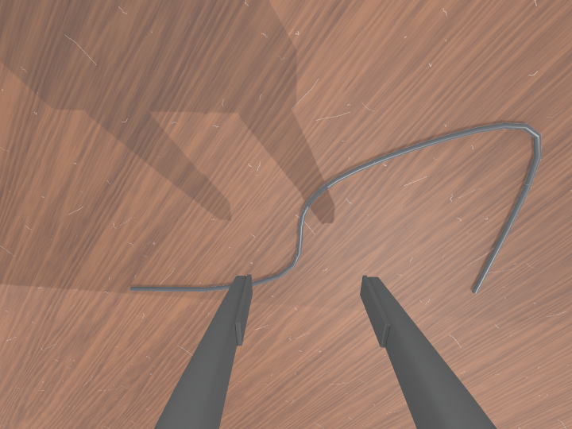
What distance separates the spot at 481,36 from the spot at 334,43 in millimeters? 74 millimeters.
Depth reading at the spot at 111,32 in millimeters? 130 millimeters.
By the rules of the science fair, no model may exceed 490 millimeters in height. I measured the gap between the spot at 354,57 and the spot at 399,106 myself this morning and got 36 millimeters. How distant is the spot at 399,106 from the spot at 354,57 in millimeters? 36 millimeters.
